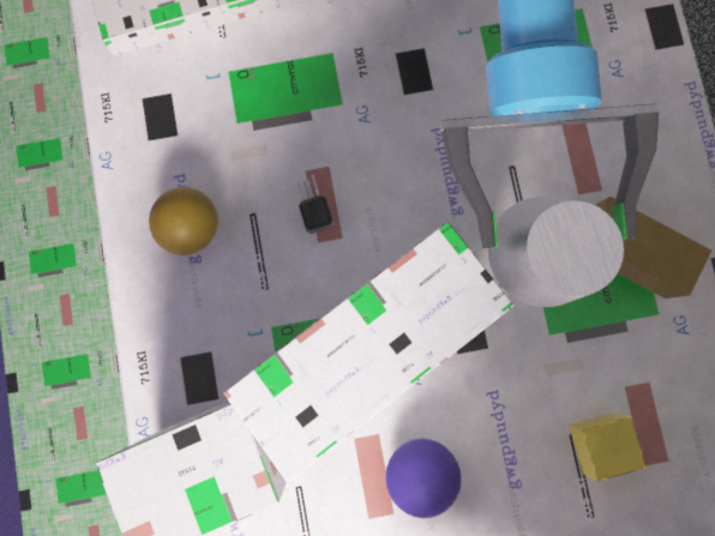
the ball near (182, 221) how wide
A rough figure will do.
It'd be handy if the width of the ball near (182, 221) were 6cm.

5cm

